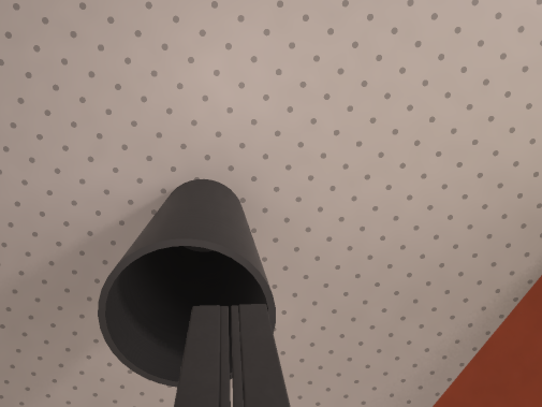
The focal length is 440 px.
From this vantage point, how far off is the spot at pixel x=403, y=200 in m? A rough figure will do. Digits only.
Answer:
0.28
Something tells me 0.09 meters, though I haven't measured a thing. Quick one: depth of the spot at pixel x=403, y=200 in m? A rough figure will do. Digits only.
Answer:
0.28
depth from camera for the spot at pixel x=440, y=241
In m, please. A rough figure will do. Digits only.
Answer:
0.29
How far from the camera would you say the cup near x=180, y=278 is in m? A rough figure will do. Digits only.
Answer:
0.25
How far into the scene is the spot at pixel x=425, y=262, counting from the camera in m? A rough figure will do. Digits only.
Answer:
0.3
